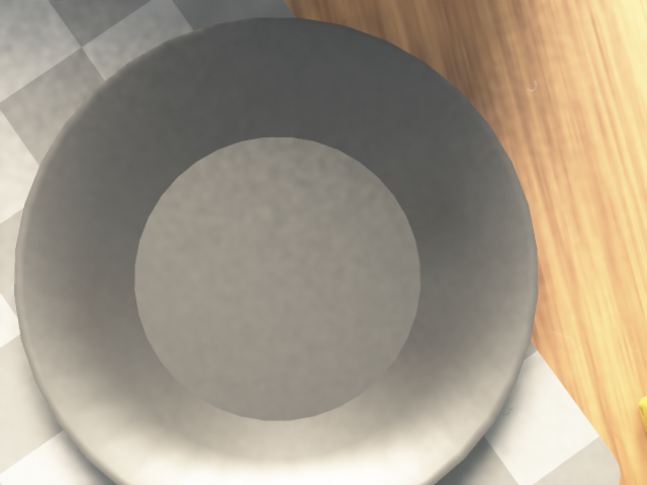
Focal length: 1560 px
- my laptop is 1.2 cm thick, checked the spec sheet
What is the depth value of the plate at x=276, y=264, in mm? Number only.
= 501
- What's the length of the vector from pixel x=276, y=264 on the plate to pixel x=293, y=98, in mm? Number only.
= 54
